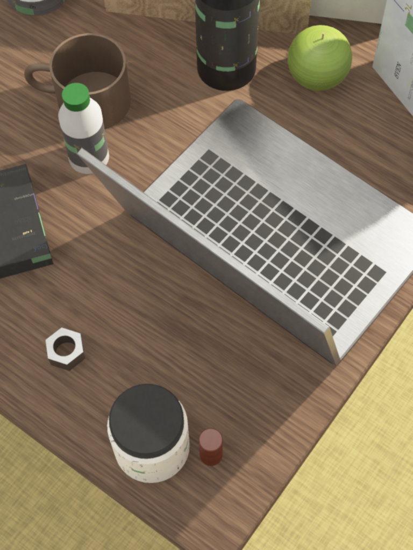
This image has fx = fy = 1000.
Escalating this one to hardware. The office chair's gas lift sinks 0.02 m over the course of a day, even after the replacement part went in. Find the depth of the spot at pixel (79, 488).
1.728 m

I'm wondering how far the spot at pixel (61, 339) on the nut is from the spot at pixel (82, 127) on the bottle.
0.242 m

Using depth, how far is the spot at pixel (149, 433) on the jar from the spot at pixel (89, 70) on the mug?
0.524 m

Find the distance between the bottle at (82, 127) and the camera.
1.133 m

